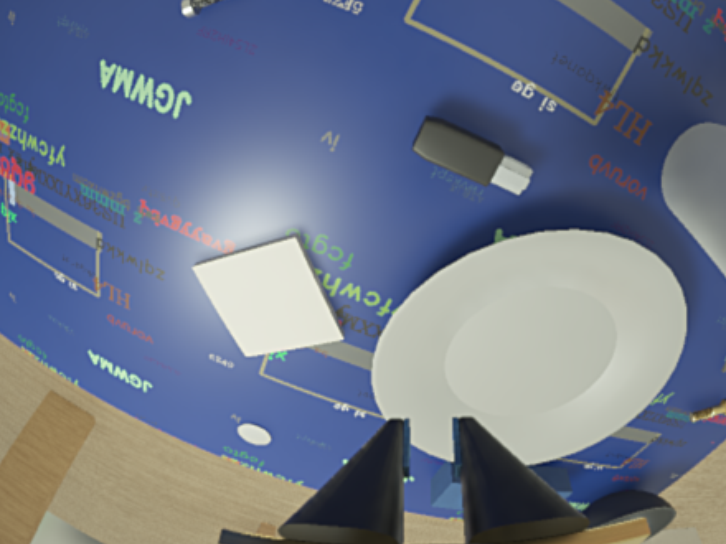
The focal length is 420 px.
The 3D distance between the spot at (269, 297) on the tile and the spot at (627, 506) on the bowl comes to 335 millimeters.
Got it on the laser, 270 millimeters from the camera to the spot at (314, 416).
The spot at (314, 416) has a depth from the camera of 270 millimeters.
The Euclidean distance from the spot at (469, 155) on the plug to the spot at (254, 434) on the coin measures 246 millimeters.
